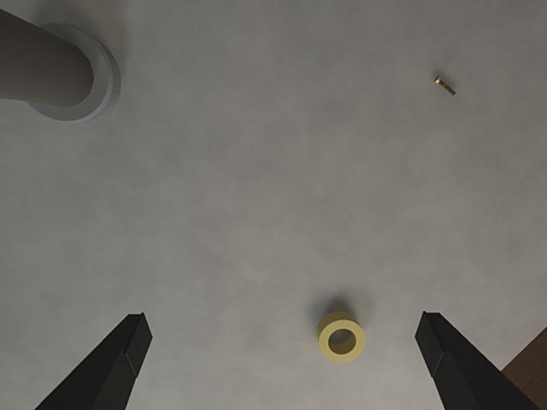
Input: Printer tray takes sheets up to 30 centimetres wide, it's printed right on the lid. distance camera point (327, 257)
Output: Approx. 35.3 centimetres.
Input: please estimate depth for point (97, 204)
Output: Approx. 33.1 centimetres.
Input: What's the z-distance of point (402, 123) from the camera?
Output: Approx. 33 centimetres.
